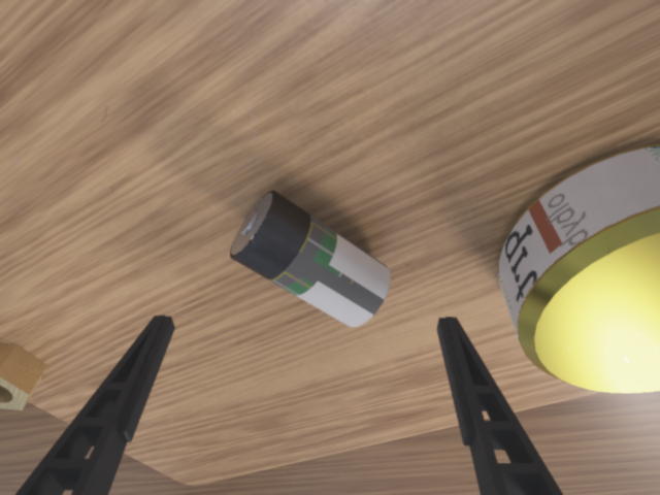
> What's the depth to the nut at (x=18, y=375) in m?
0.212
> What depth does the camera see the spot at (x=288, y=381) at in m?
0.225
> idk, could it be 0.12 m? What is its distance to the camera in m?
0.225
